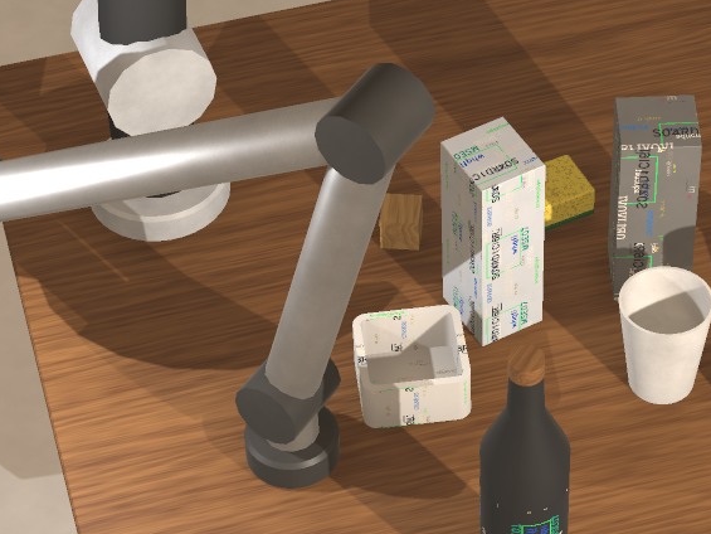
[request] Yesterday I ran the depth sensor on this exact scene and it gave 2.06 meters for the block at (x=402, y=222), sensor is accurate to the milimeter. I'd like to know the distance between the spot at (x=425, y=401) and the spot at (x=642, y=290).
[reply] 0.17 meters
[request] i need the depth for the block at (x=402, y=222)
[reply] 2.06 meters
